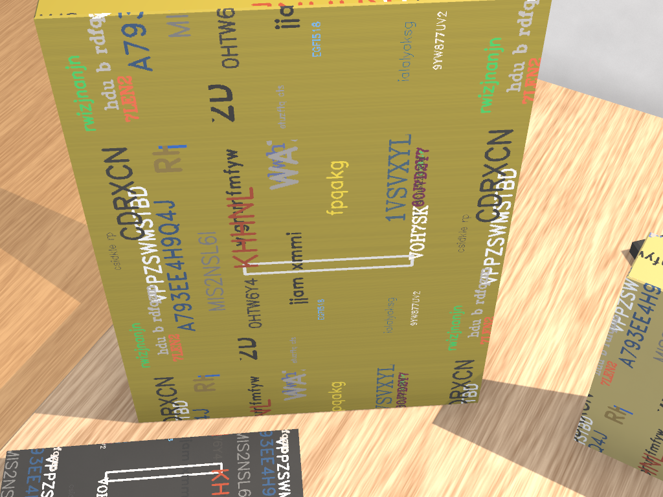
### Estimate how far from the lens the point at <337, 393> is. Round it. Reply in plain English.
Depth: 0.61 meters.

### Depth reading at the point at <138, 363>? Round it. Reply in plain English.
0.57 meters.

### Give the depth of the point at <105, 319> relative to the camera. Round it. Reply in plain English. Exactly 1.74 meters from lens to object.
Depth: 1.74 meters.

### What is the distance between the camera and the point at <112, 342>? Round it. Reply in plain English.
That's 0.66 meters.

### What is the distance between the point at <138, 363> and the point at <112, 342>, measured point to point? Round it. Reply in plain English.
It comes to 0.09 meters.

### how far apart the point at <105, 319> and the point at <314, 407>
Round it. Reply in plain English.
I get 1.19 meters.

